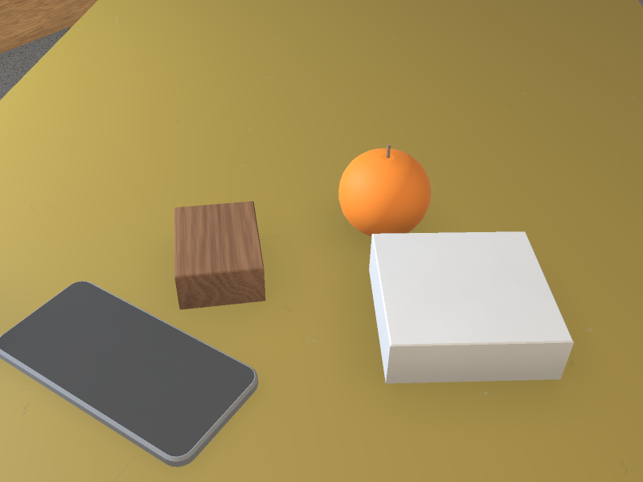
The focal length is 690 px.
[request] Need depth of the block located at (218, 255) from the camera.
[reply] 45.2 centimetres
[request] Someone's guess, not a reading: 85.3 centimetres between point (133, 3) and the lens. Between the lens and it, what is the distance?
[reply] 87.5 centimetres
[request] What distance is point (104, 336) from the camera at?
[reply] 42.4 centimetres
